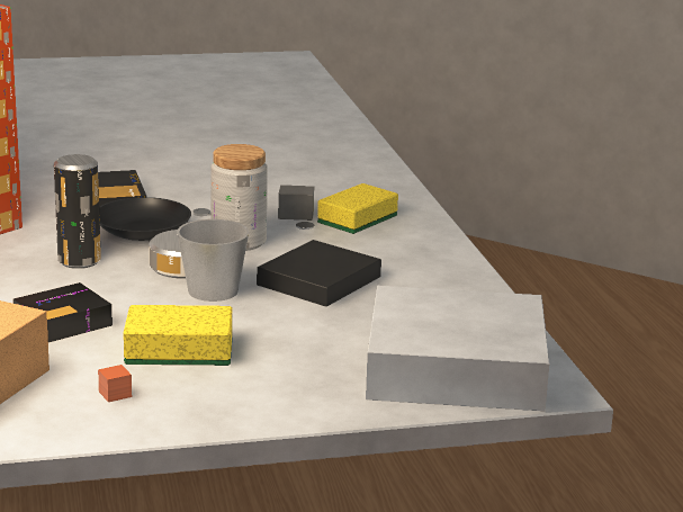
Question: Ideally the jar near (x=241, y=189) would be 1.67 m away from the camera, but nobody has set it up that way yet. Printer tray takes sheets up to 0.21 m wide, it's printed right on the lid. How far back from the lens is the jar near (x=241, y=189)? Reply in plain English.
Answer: 1.87 m, roughly.

